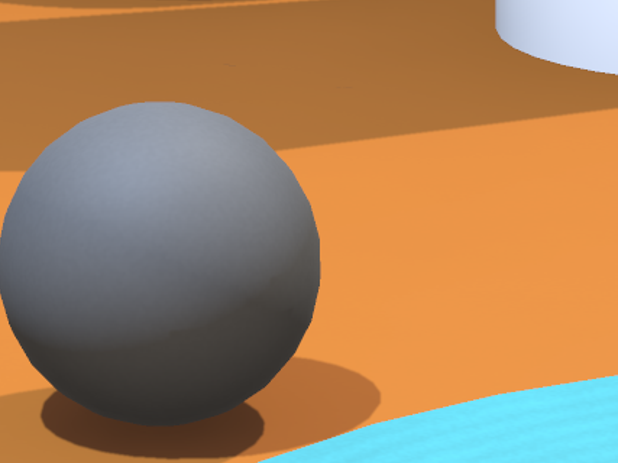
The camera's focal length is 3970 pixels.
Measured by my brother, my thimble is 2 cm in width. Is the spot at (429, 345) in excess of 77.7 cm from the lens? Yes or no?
No.

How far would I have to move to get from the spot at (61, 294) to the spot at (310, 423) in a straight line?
About 3.9 cm.

